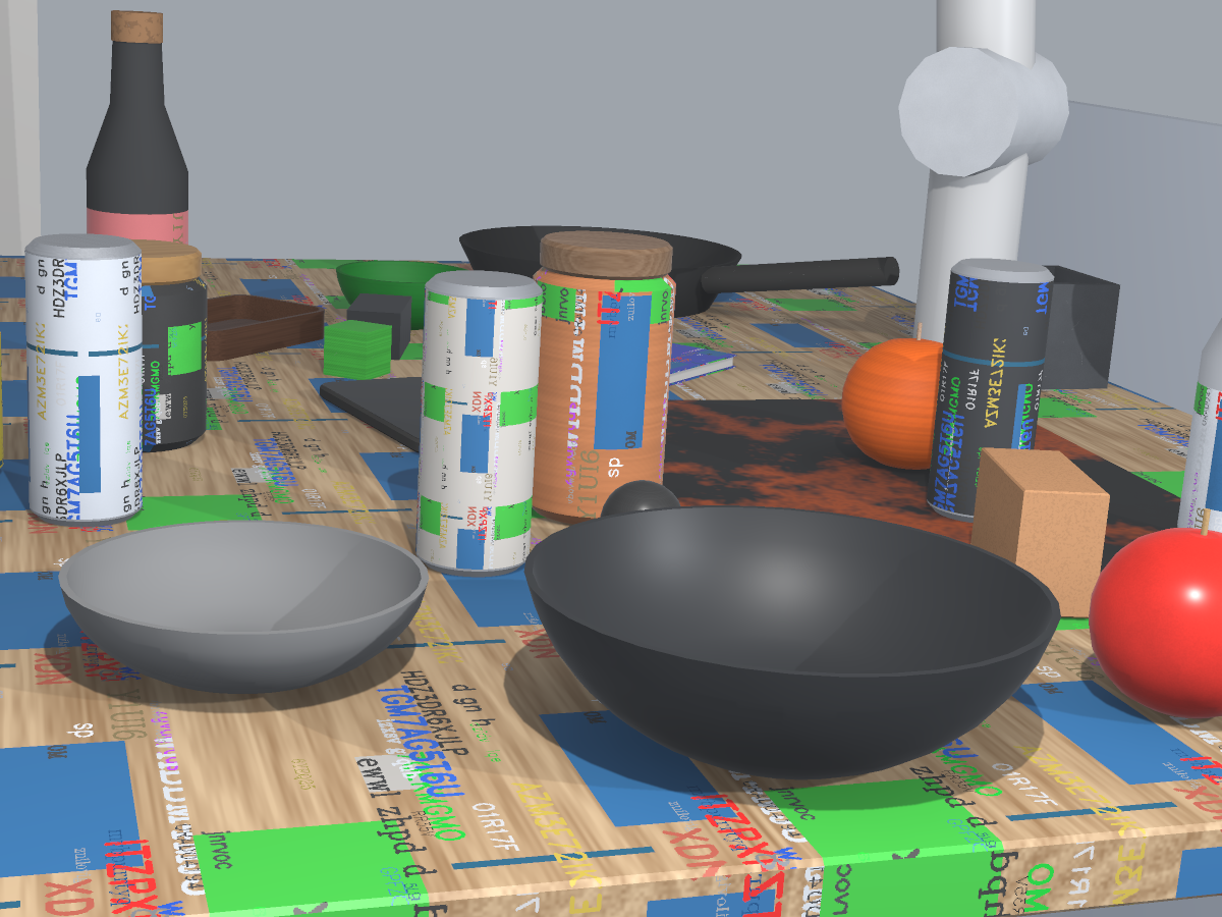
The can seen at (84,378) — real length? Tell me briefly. 13.8 cm.
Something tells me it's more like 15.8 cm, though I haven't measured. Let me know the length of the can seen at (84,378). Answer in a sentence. It's about 13.8 cm long.
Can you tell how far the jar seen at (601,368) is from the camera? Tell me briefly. 92.4 cm from the camera.
